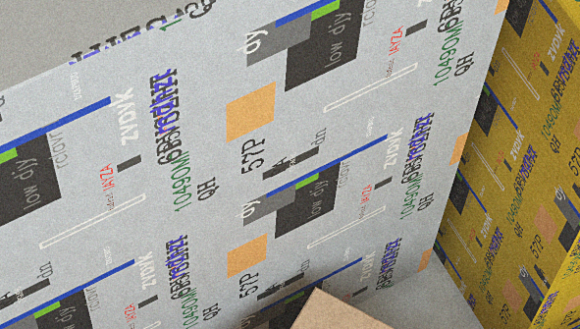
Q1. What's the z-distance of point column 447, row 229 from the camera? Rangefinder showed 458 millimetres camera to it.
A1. 458 millimetres

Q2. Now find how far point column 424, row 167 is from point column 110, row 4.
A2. 158 millimetres

